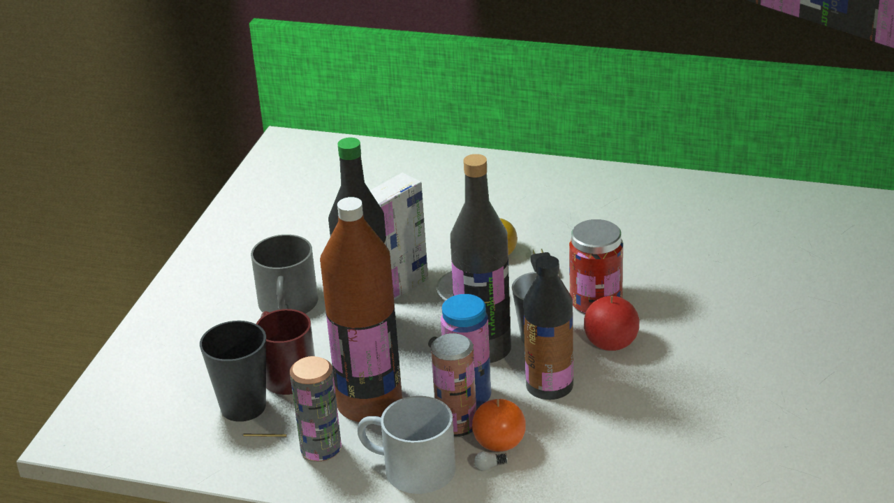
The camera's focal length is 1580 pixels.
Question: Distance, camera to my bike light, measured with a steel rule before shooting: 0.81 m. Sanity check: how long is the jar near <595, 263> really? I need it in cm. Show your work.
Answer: Distance ≈ 220.2 cm
Endpoints: (596, 219), (596, 300)
Apparent size = 300 - 219 = 81 px
Physical size = distance · apparent size / focal length = 220.2 · 81 / 1580 = 11.3 cm
